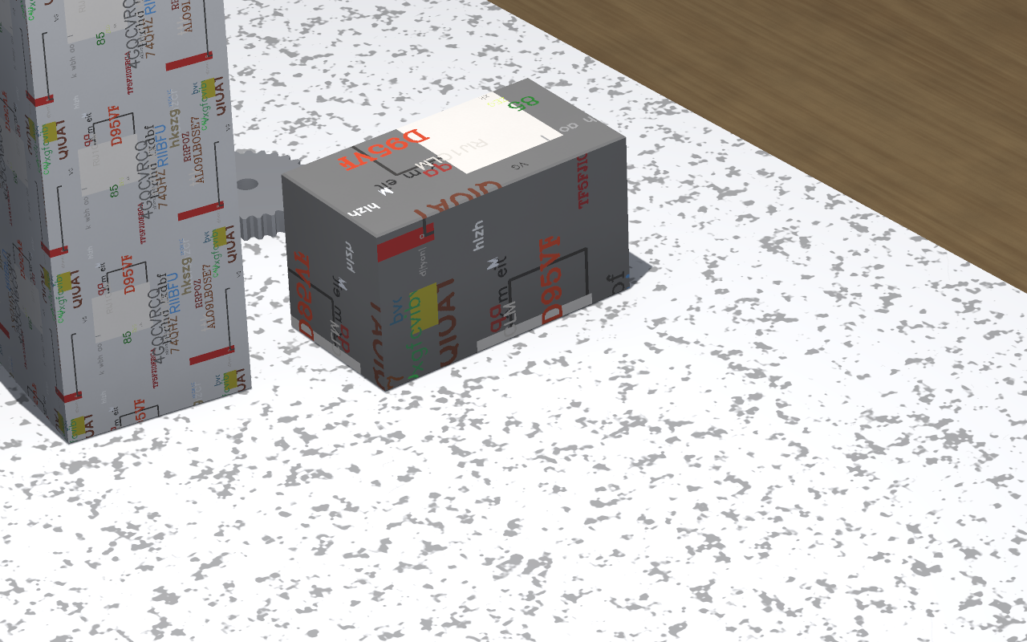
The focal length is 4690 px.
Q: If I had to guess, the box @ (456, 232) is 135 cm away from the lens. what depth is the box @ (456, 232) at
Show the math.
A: True span ≈ 13.7 cm
Opposite edges: (290, 299), (626, 168)
Span in pixels = √((626 - 290)² + (299 - 168)²) = 361 px
Distance from the camera = focal length · true span / span in pixels = 4690 · 13.7 / 361 = 178.0 cm
